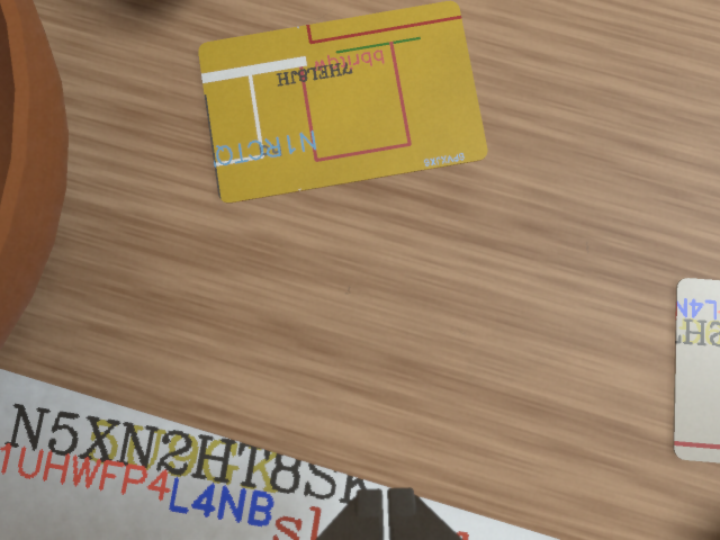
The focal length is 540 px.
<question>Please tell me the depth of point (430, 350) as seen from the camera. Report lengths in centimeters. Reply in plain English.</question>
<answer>16.5cm from the camera.</answer>
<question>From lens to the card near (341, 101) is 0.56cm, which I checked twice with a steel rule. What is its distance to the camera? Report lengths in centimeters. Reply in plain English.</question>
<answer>It looks closer to 17.4cm, so I'd double-check that 0.56cm.</answer>
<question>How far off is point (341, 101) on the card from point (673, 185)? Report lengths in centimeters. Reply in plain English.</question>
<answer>About 10.7cm, straight-line.</answer>
